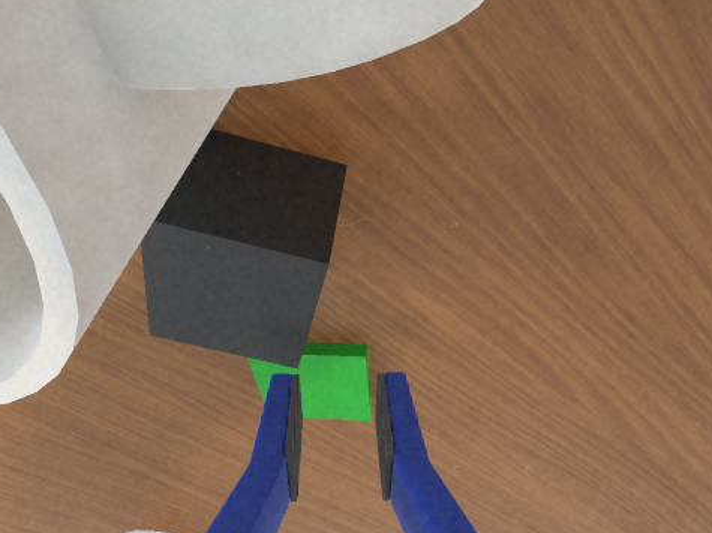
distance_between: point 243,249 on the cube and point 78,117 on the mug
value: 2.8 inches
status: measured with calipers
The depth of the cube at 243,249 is 4.2 inches.
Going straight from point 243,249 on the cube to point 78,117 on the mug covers 2.8 inches.
